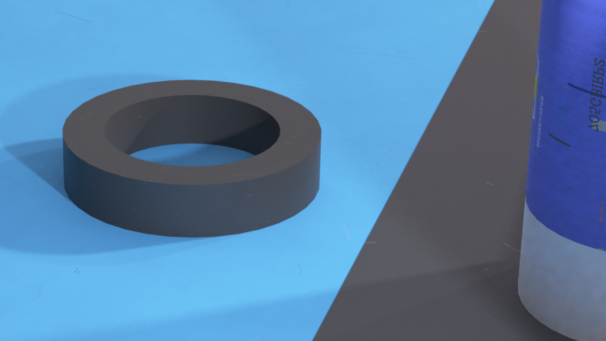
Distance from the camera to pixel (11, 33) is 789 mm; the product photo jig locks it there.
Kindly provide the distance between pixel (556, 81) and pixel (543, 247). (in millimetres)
Roughly 53 mm

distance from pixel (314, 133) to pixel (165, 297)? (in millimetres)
Roughly 98 mm

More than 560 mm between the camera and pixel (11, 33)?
Yep

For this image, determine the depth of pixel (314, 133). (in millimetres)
Roughly 661 mm

